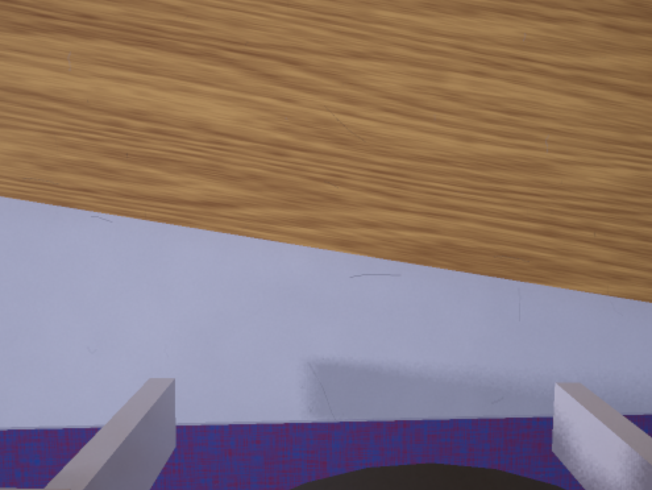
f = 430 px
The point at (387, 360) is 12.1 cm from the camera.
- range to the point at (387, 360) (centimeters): 12.1
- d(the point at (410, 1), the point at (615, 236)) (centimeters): 8.2
